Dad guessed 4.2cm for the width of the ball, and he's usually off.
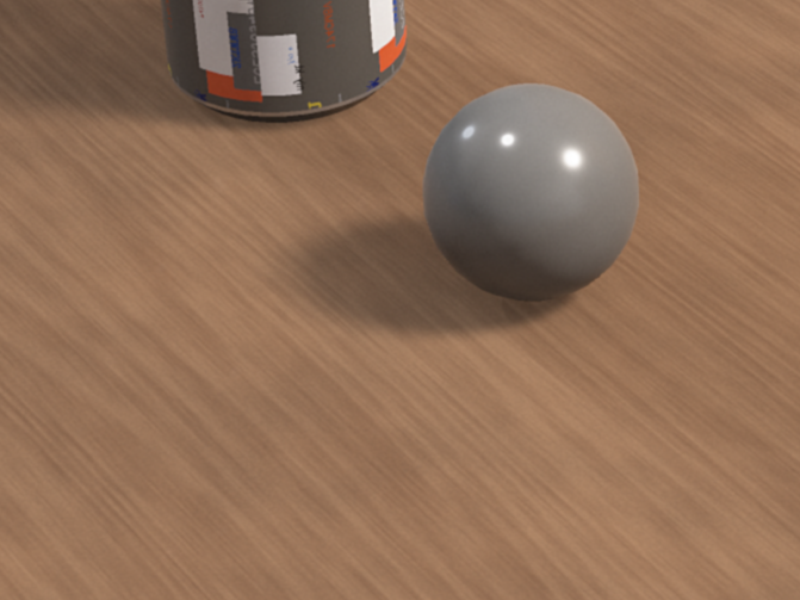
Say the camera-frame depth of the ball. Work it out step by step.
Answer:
Actual span ≈ 4.2 cm
Edges: (454, 116), (607, 269)
Apparent span = √((607 - 454)² + (269 - 116)²) = 216 px
Focal length ≈ 3610 px
Distance from the camera = focal length × actual span / apparent span = 3610 × 4.2 / 216 = 70.2 cm
